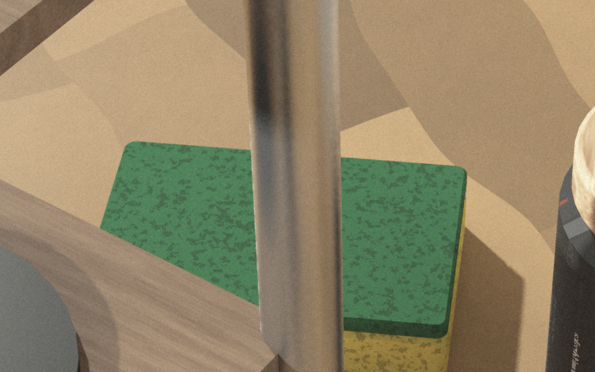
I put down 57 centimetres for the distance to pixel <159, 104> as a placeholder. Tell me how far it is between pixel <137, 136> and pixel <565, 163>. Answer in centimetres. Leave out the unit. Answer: 15
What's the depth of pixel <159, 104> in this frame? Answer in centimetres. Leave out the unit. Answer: 74
